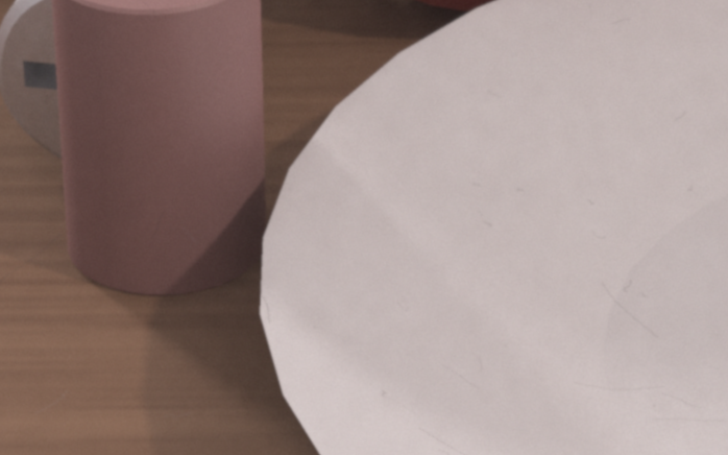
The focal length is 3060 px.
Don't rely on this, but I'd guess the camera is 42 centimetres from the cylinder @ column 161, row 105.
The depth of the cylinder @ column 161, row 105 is 47 centimetres.
